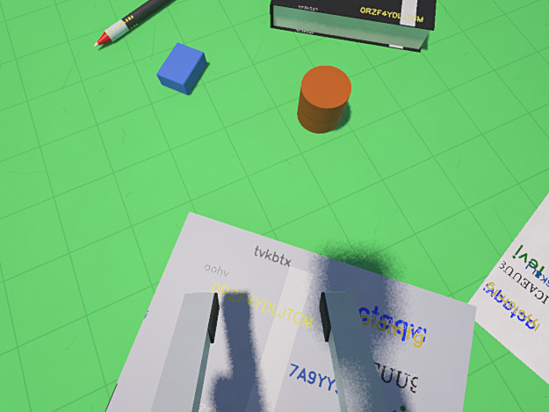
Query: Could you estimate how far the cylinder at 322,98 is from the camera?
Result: 17.8 centimetres
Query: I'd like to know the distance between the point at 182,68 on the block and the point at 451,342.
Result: 23.6 centimetres
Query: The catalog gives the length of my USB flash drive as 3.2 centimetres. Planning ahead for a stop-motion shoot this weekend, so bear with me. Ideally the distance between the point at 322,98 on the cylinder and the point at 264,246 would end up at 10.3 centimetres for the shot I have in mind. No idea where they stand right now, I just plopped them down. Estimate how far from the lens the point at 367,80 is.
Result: 21.7 centimetres
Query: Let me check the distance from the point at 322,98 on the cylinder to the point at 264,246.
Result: 9.5 centimetres
